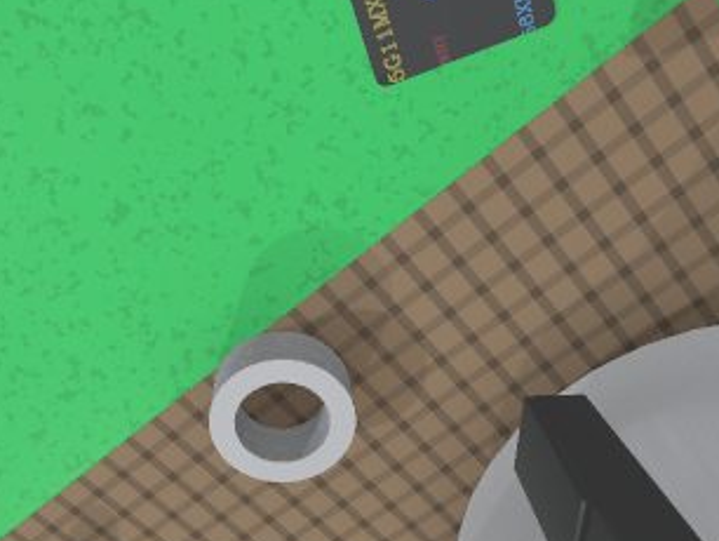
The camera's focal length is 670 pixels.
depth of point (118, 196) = 205 mm
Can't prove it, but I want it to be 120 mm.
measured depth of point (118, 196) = 205 mm
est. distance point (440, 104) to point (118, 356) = 136 mm
